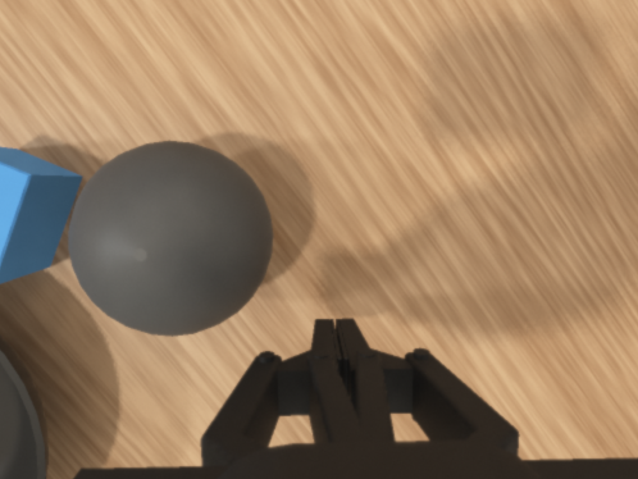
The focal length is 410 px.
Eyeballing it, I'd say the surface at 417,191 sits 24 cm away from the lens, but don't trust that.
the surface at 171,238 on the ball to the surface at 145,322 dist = 2.9 cm
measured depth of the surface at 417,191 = 17.7 cm
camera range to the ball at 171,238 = 11 cm
